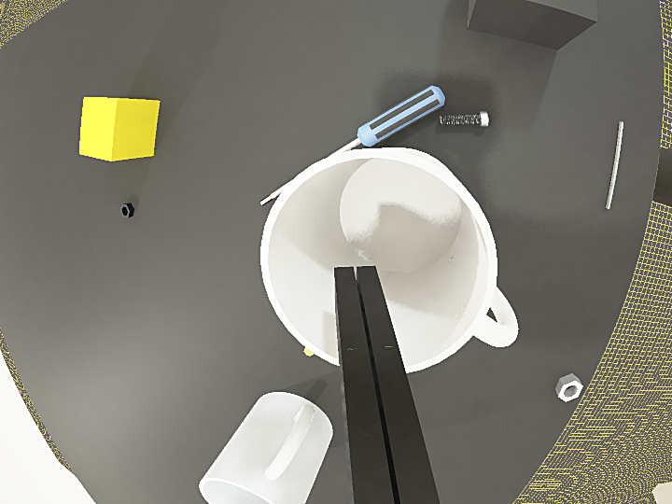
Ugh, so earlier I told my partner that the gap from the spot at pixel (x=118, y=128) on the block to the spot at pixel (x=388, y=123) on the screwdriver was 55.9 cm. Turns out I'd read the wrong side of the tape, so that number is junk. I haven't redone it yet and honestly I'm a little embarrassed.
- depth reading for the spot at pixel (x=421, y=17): 17.7 cm
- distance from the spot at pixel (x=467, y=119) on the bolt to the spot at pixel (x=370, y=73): 6.8 cm
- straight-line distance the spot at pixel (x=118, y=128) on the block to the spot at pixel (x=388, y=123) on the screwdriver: 19.6 cm
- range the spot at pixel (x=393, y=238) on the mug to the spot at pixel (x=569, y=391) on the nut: 19.6 cm
